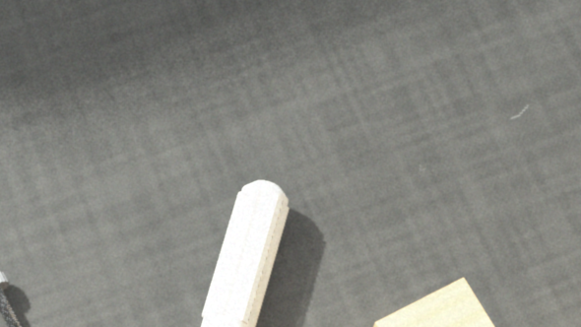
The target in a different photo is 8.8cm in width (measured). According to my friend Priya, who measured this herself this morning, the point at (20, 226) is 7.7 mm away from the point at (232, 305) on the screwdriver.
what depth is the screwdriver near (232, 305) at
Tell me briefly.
Looks like 47.9cm.
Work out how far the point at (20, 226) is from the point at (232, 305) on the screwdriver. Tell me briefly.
7.7 mm can't be right. It looks like about 7.7cm.
